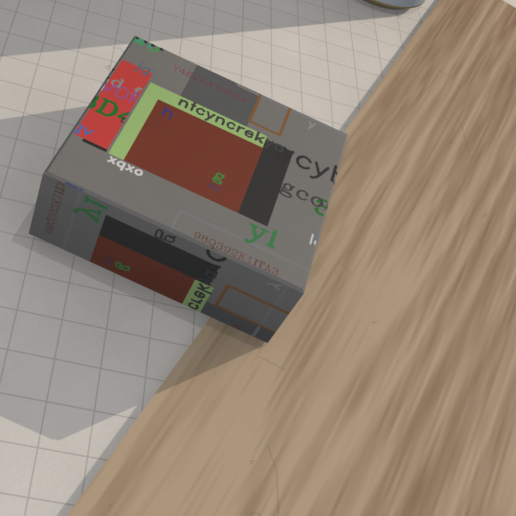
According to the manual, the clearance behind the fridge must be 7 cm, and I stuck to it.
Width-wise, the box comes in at 7.7 cm.
